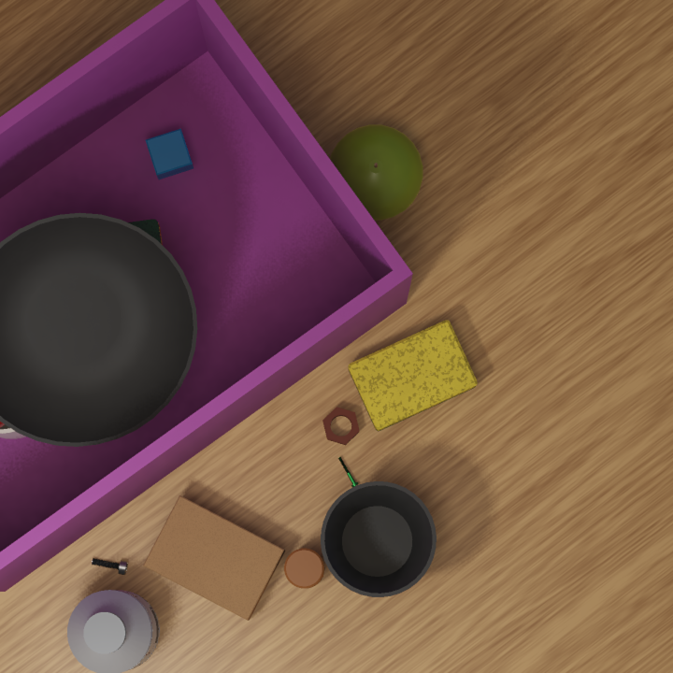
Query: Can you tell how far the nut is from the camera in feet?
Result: 7.7 ft
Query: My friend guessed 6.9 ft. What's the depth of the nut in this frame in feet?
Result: 7.7 ft
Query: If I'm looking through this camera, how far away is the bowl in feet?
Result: 7.3 ft
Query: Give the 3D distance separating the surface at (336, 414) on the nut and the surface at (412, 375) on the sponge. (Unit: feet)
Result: 0.2 ft
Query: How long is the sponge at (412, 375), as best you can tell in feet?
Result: 0.3 ft
